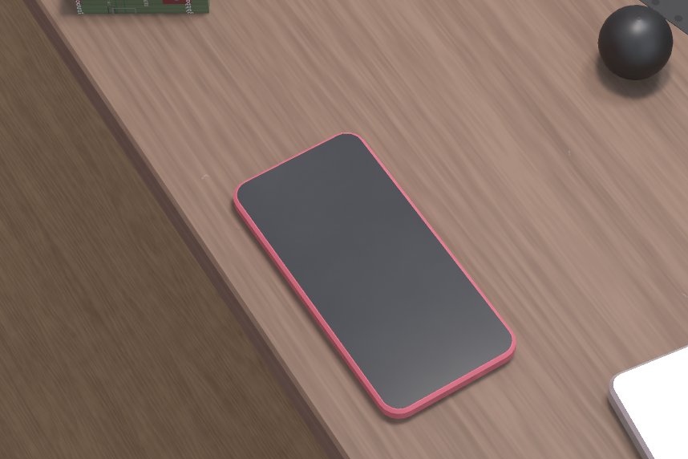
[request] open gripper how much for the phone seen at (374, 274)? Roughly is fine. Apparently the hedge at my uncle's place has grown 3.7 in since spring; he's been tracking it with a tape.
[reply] roughly 3 in
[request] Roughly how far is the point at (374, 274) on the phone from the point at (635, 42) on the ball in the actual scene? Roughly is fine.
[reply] roughly 7 in
